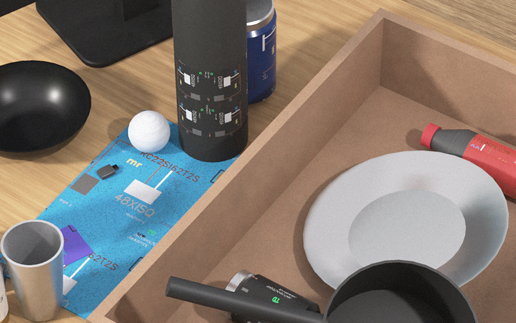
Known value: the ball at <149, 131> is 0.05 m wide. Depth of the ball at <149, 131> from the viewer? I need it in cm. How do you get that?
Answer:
Real size ≈ 5.0 cm (as stated)
Edge pixels: (128, 131), (169, 131)
Size in pixels = 169 − 128 = 41 px
Focal length ≈ 1760 px
Distance from the camera = focal length × real size ÷ size in pixels = 1760 × 5.0 ÷ 41 = 214.6 cm
